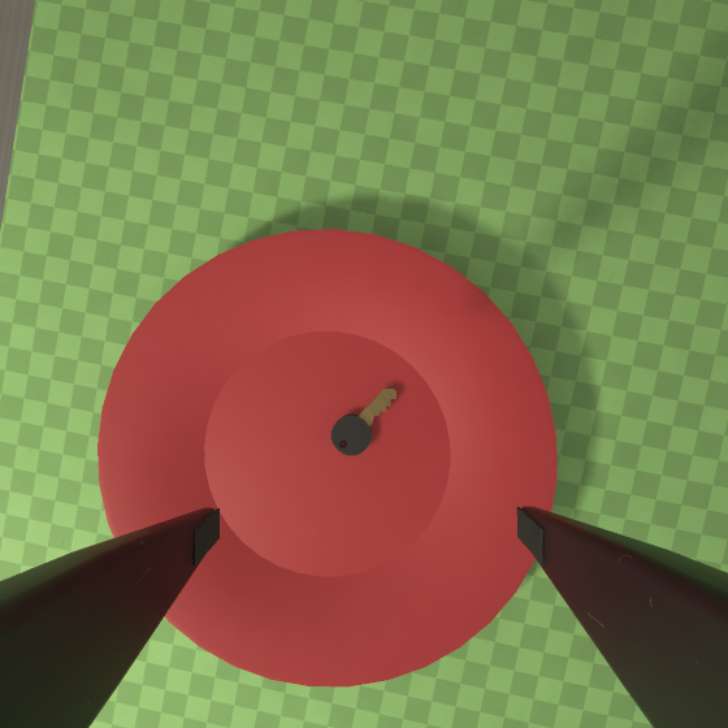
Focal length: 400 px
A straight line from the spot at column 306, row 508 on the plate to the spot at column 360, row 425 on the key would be 5.3 cm long.
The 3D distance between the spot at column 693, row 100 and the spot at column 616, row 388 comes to 14.5 cm.
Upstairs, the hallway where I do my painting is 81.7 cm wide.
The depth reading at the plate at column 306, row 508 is 20.6 cm.
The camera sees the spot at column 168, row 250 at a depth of 20.9 cm.
